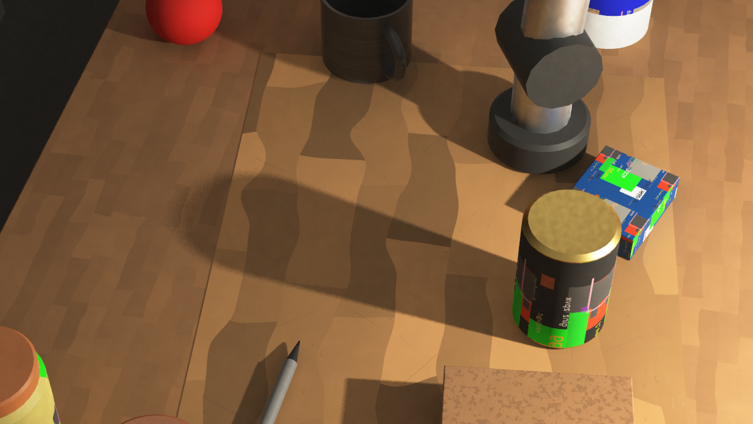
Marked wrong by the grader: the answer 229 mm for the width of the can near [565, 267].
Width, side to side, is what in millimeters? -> 72
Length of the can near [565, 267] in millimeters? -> 126
